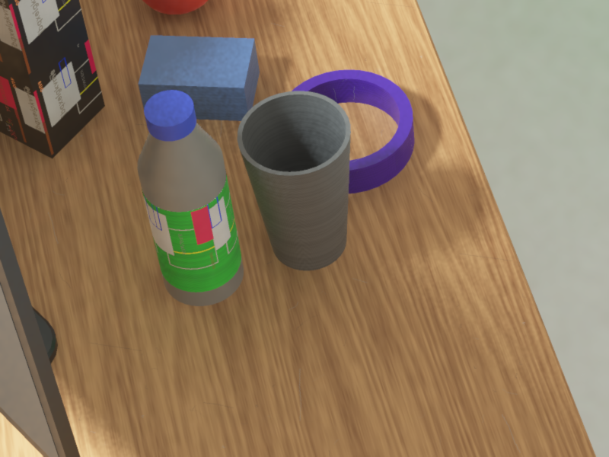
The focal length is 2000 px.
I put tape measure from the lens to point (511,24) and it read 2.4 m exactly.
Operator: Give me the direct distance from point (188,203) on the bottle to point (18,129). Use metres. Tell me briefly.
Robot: 0.22 metres
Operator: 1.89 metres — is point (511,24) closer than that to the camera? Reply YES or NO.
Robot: NO
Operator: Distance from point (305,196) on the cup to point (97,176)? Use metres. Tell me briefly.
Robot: Straight line: 0.2 metres.
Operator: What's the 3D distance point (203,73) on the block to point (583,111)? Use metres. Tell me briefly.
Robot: Straight line: 1 metre.
